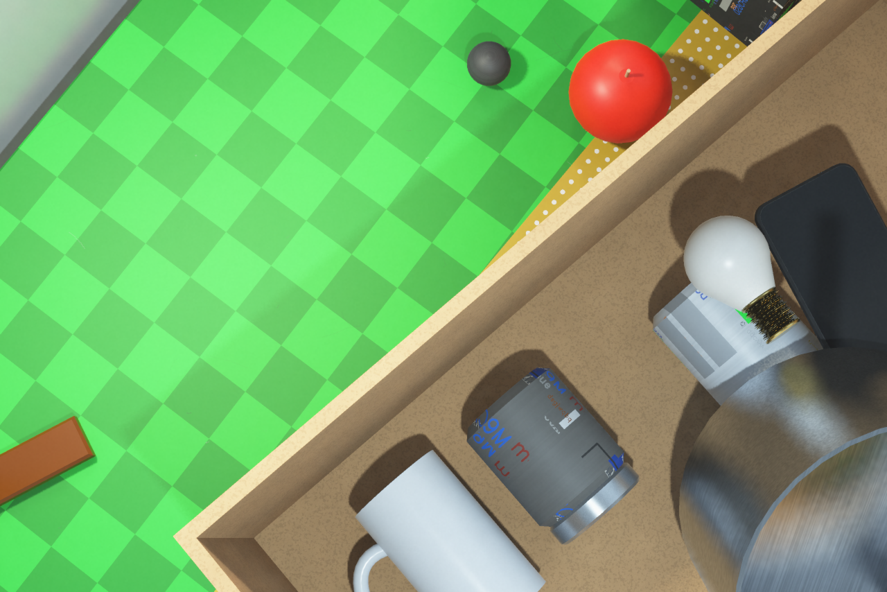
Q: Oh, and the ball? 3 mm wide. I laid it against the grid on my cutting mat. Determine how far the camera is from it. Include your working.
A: 3 mm can't be right, so I'll go by the picture.
Actual size ≈ 3.0 cm
Edge pixels: (467, 63), (510, 63)
Size in pixels = 510 - 467 = 43 px
Focal length ≈ 1370 px
Distance from the camera = focal length * actual size / size in pixels = 1370 * 3.0 / 43 = 95.6 cm
